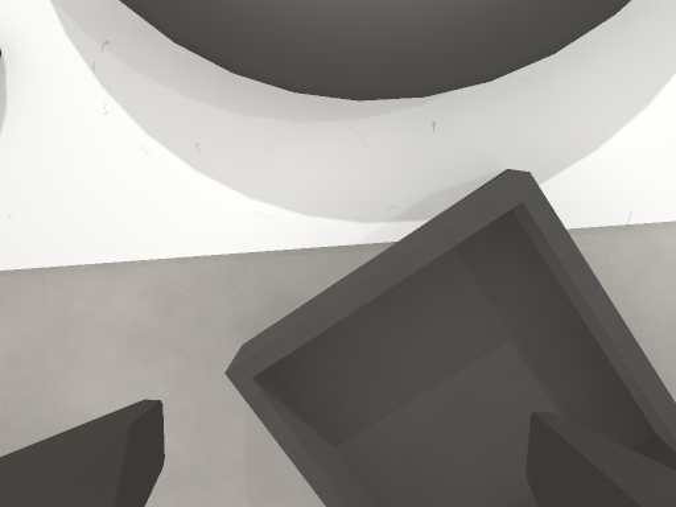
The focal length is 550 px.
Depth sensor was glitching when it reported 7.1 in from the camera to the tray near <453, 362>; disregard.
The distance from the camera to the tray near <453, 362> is 8.1 in.
